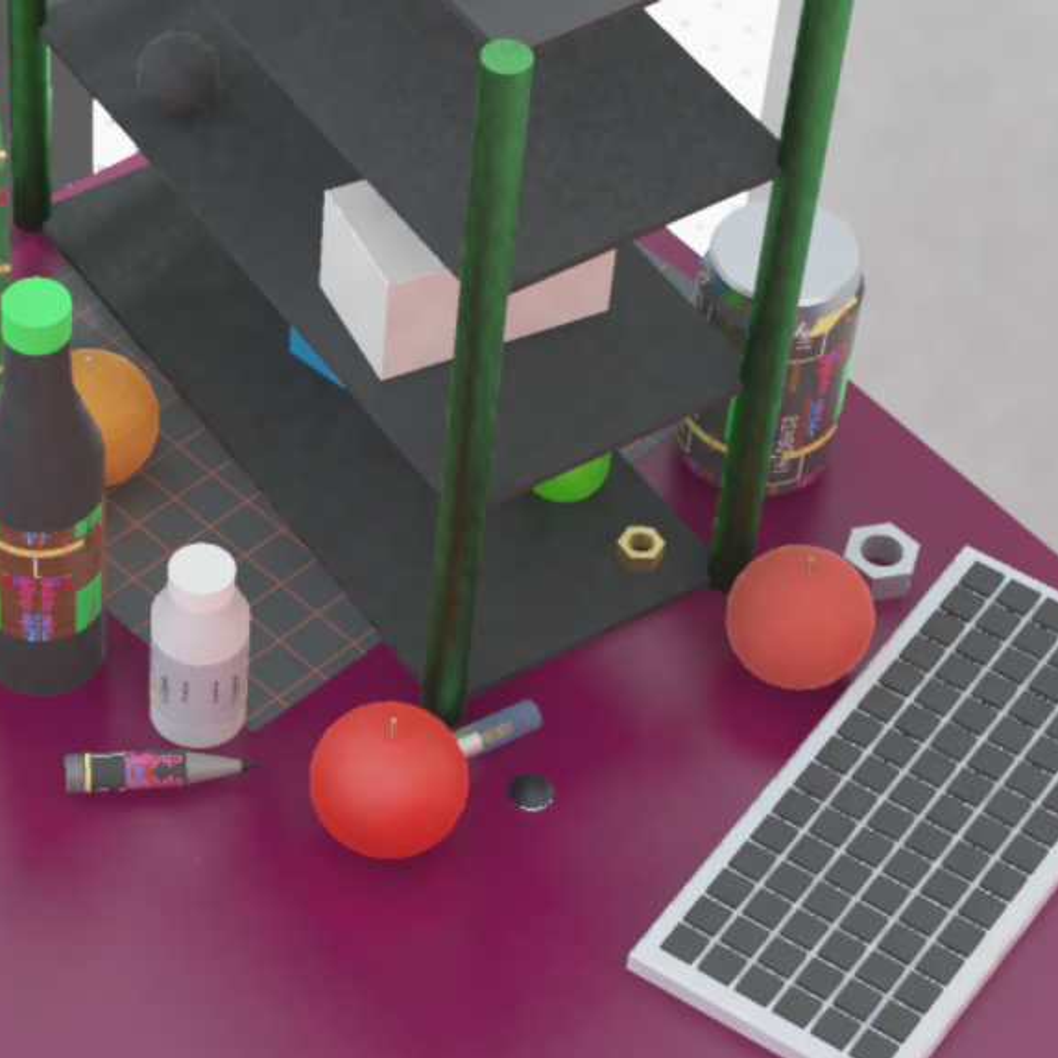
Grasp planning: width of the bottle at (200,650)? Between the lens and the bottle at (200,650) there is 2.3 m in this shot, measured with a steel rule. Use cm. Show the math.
Depth ≈ 230.0 cm (as stated)
Edges: (153, 645), (249, 647)
Size in pixels = sqrt((249 - 153)^2 + (647 - 645)^2) = 96 px
Focal length ≈ 4120 px
Physical size = depth * size in pixels / focal length = 230.0 * 96 / 4120 = 5.4 cm
